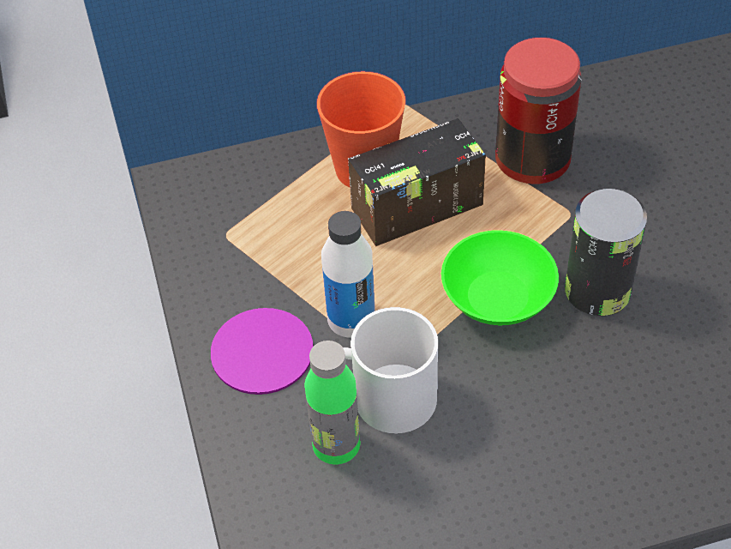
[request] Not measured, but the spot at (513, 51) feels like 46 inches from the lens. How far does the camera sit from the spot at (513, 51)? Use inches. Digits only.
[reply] 50.8
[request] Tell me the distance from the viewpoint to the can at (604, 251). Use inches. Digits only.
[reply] 46.3
